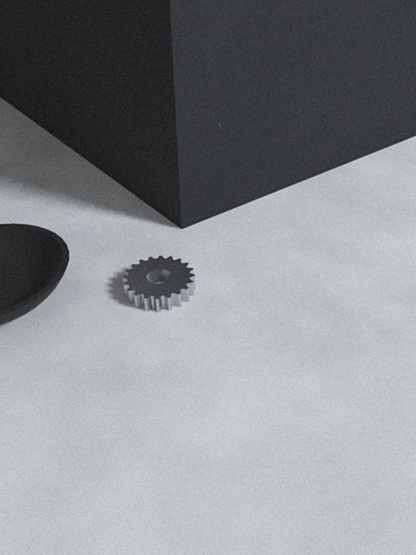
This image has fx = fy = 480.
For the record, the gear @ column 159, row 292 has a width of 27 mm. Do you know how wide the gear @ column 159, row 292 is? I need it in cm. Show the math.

True size = 2.7 cm, as given
No estimate is needed, so the answer is 2.7 cm.
